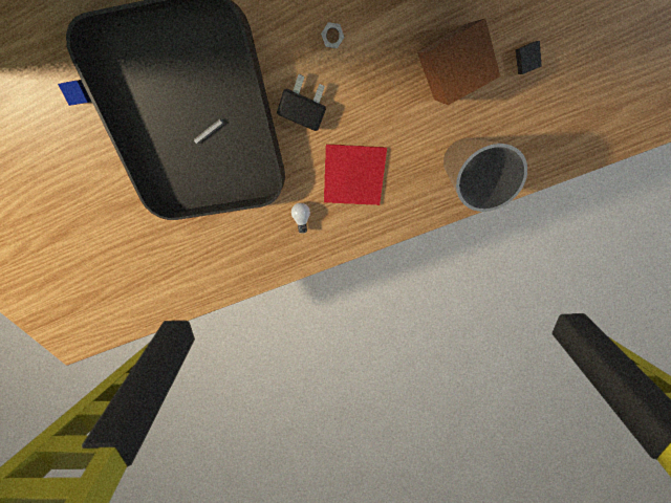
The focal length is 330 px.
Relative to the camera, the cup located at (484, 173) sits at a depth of 36.4 cm.
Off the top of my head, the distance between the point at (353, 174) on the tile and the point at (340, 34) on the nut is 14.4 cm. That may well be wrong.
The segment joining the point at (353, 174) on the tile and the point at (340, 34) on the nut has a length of 13.8 cm.
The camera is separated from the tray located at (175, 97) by 33.9 cm.
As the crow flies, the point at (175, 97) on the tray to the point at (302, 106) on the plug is 13.4 cm.
